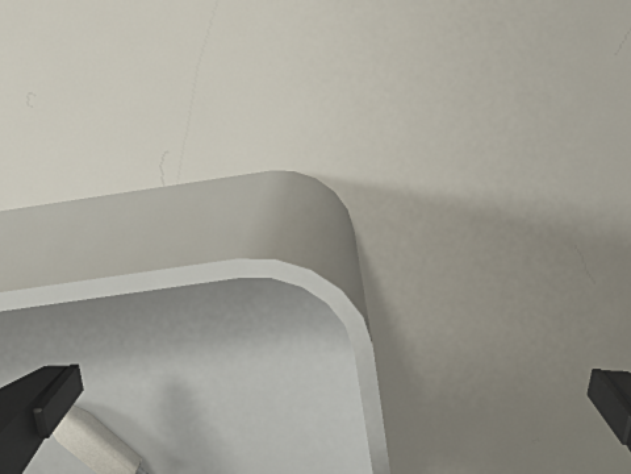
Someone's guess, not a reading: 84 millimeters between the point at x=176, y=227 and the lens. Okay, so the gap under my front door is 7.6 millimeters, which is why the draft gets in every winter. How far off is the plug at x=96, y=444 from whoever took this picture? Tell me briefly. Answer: Somewhere near 157 millimeters.
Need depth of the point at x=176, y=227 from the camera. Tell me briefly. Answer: 104 millimeters, roughly.
